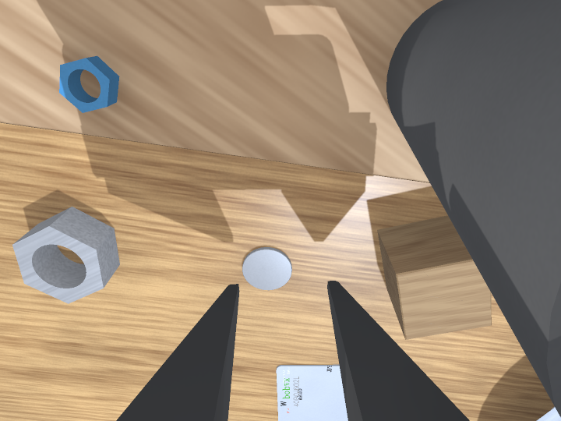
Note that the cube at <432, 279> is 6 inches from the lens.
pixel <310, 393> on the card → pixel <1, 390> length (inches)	8
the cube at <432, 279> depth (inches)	6
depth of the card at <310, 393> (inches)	9
